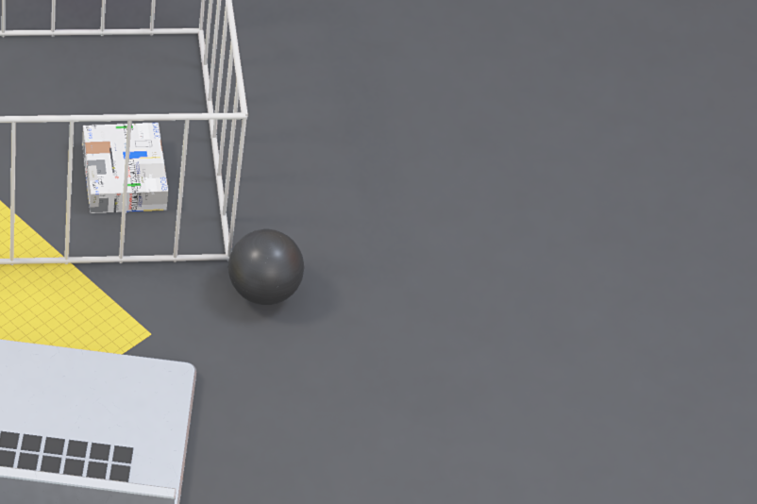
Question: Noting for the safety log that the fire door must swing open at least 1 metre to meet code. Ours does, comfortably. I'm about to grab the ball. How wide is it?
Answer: Roughly 0.06 metres.

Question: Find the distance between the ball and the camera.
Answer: Roughly 2 metres.

